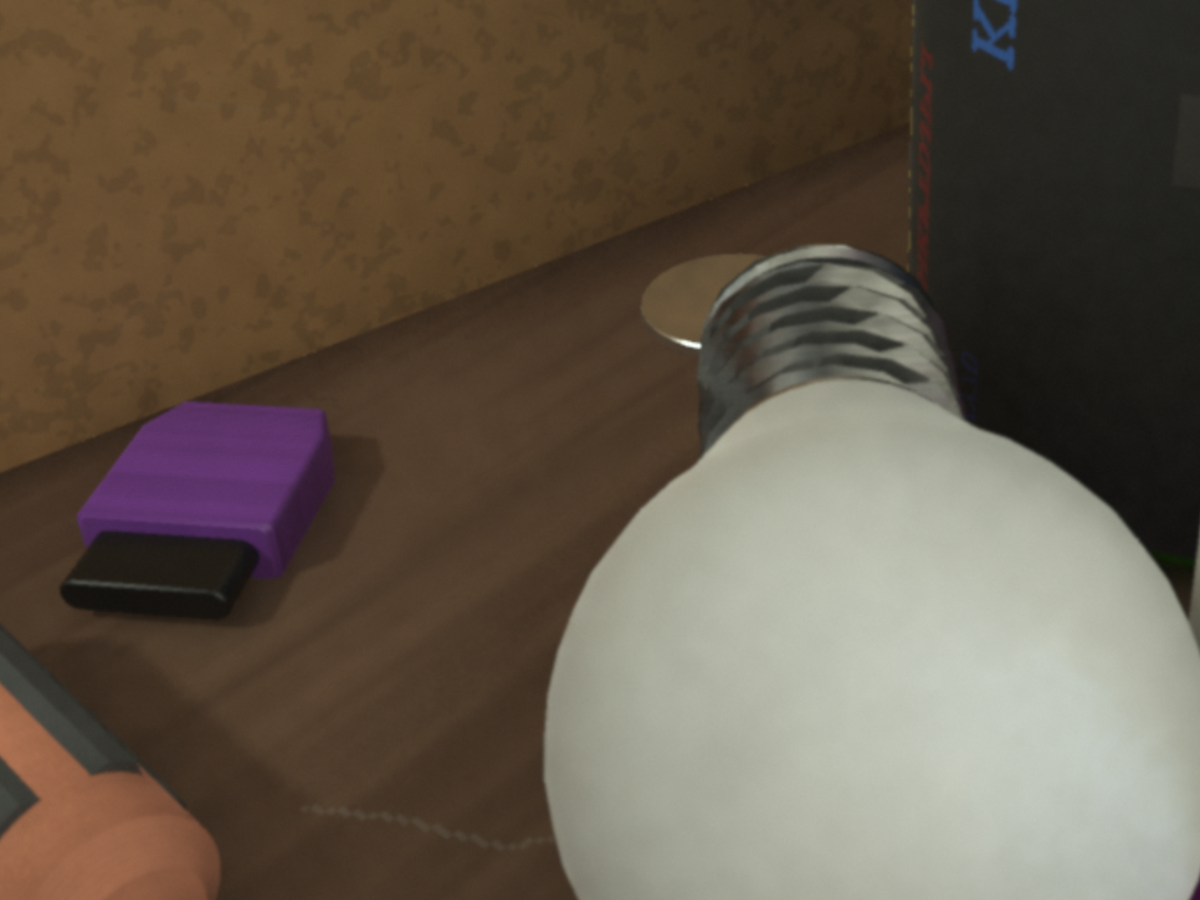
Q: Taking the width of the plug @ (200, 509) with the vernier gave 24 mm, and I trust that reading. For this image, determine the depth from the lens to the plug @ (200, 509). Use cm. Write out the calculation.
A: Real size = 2.4 cm, as given
Edges: (88, 500), (313, 518)
Apparent size = √((313 - 88)² + (518 - 500)²) = 226 px
Focal length ≈ 1780 px
Distance from the camera = focal length · real size / apparent size = 1780 · 2.4 / 226 = 18.9 cm
